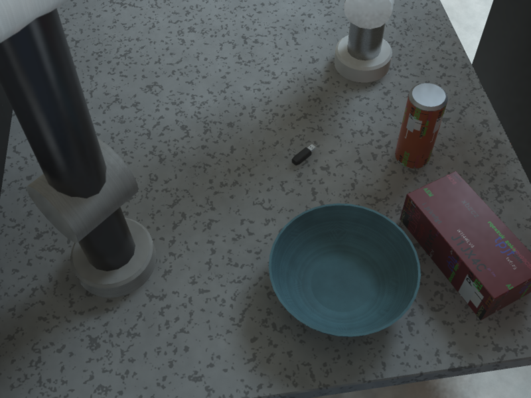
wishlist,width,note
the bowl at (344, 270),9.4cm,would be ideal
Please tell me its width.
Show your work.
Depth ≈ 76.2 cm
Opposite edges: (269, 270), (419, 270)
Size in pixels = 419 − 269 = 150 px
Focal length ≈ 600 px
Physical size = depth × size in pixels ÷ focal length = 76.2 × 150 ÷ 600 = 19.1 cm
